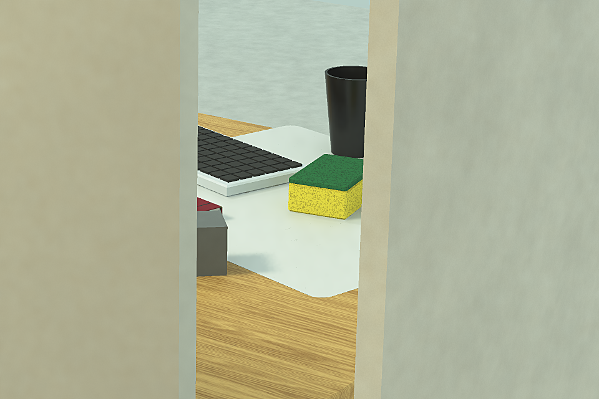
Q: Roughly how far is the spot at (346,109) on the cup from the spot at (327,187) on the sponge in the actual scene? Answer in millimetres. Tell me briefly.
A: About 231 millimetres apart.
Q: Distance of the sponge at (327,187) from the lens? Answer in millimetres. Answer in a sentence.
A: It's about 1781 millimetres away.
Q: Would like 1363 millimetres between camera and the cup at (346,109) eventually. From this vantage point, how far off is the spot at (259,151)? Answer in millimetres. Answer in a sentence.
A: It's about 1969 millimetres away.
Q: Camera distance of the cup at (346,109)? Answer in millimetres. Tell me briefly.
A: Around 1989 millimetres.
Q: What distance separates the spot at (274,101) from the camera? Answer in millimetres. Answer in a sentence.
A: The camera is 5448 millimetres from the spot at (274,101).
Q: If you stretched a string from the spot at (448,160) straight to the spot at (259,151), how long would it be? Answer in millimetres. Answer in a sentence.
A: I get 923 millimetres.
